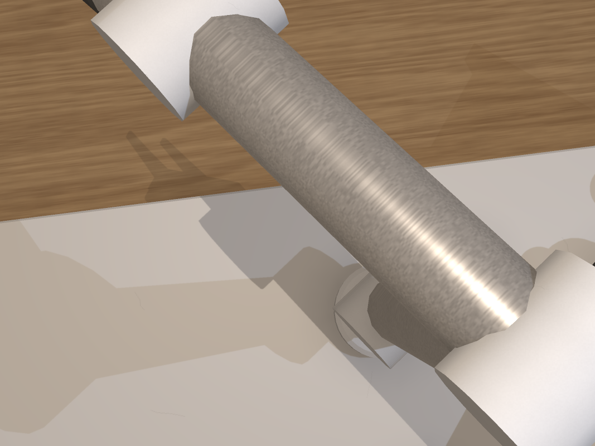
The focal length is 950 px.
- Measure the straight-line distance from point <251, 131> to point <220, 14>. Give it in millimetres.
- ~55 mm
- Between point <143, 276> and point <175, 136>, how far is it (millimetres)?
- ~810 mm
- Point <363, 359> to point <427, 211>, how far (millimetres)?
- ~474 mm
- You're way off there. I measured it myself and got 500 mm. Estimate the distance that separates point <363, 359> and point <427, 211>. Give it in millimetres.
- 500 mm
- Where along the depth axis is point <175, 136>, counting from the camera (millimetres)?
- ~1711 mm
